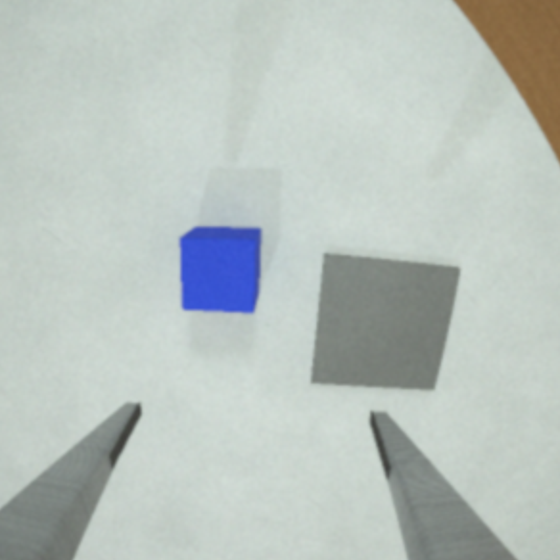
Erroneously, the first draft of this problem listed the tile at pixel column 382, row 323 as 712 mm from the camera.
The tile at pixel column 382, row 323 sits 267 mm from the camera.
